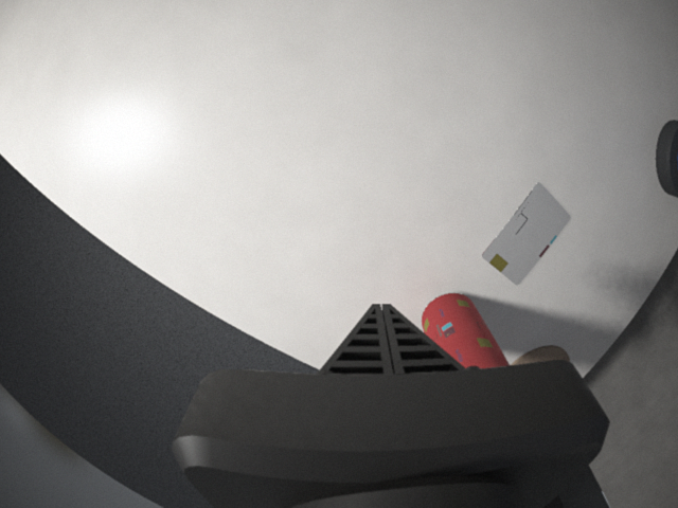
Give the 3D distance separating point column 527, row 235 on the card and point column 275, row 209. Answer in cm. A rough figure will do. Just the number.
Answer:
22
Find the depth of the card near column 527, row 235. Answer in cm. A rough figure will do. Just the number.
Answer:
25
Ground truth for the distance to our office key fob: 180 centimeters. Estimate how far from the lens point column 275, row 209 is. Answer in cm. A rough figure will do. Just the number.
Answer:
26
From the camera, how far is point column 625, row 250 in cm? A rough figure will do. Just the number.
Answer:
24
